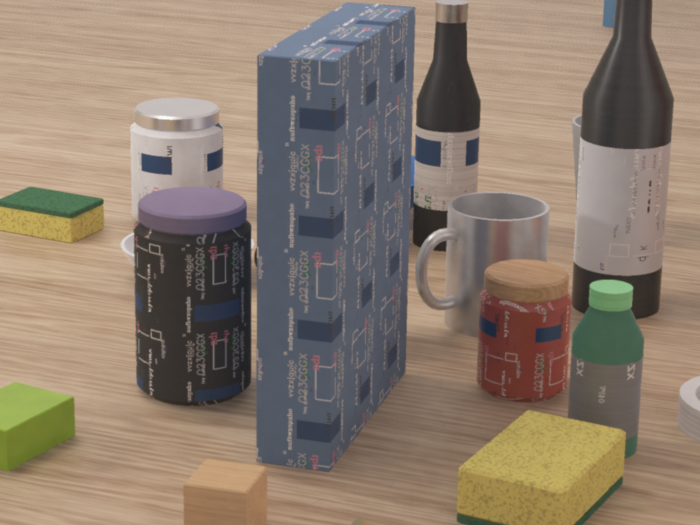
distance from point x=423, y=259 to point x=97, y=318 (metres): 0.28
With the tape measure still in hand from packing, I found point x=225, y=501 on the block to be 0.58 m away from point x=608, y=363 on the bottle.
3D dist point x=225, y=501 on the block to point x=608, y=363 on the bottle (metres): 0.58
